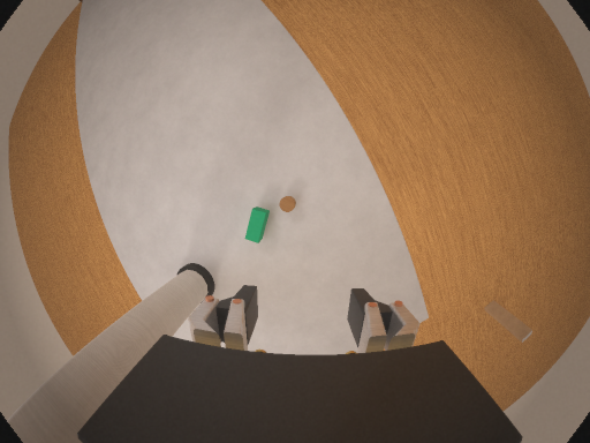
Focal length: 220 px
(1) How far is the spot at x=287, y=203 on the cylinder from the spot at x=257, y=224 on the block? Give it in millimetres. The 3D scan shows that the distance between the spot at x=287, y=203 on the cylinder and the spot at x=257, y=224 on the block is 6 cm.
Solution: 60 millimeters.
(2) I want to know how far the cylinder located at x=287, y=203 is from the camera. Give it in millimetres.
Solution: Roughly 355 millimeters.
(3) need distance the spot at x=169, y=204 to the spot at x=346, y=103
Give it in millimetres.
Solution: Roughly 922 millimeters.
